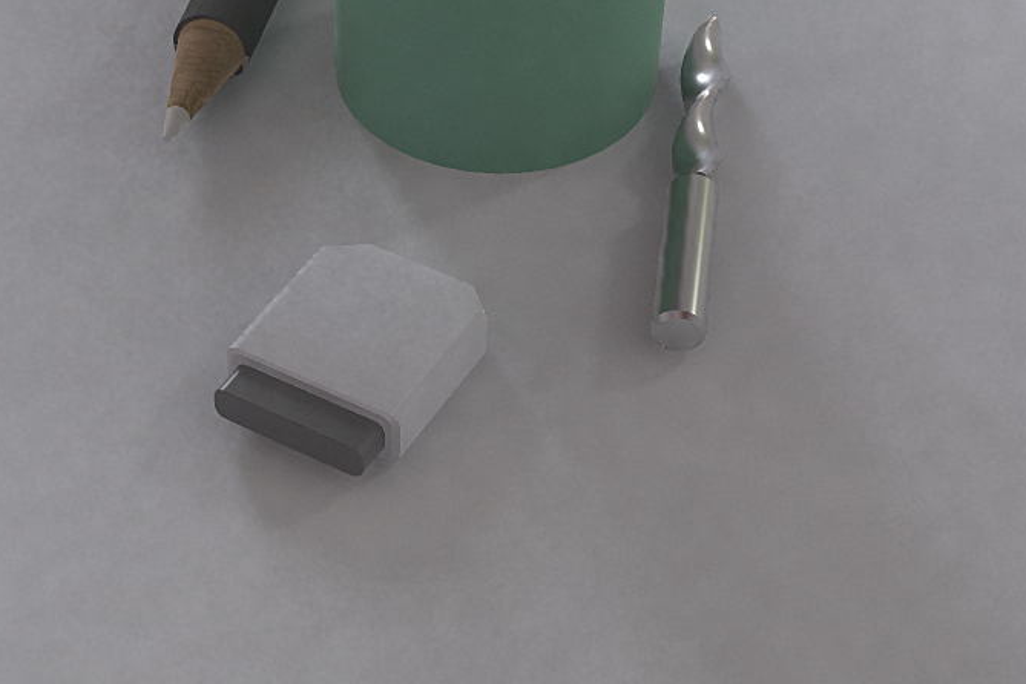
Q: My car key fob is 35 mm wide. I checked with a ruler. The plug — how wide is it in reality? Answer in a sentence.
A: It's about 34 mm across.
